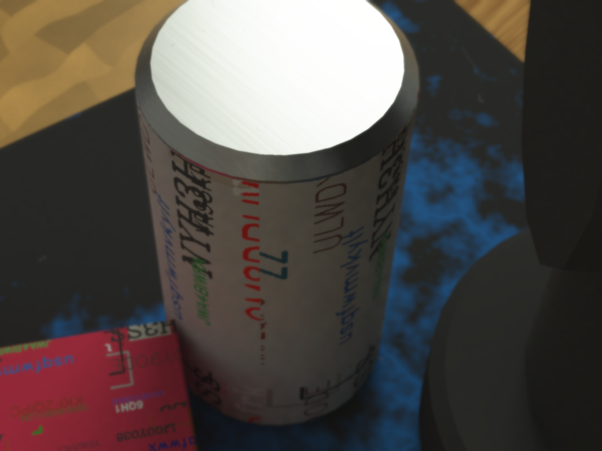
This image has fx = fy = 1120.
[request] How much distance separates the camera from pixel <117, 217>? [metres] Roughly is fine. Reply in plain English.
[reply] I'd estimate 0.38 m.
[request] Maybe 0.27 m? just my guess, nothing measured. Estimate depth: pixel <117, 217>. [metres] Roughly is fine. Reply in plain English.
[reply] It's 0.38 m away.
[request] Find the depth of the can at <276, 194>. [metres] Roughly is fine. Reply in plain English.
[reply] 0.24 m or so.
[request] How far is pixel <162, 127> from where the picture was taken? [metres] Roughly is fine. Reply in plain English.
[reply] Pixel <162, 127> sits about 0.25 m away.
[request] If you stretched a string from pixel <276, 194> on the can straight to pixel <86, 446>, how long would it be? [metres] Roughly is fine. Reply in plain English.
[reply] Around 0.09 m, point to point.
